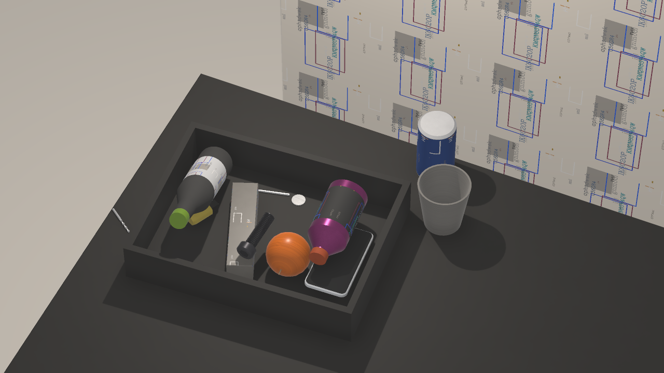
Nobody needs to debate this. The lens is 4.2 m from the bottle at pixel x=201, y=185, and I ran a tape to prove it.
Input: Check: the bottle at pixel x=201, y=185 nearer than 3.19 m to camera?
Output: no
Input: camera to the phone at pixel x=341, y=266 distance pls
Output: 4.19 m
